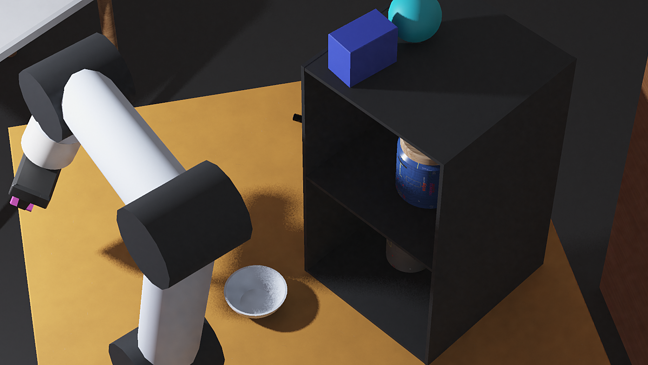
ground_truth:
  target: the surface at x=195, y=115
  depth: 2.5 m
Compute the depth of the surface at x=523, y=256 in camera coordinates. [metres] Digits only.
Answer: 2.23
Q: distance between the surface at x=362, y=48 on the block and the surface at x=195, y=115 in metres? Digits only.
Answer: 0.63
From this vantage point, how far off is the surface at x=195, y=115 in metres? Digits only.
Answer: 2.5
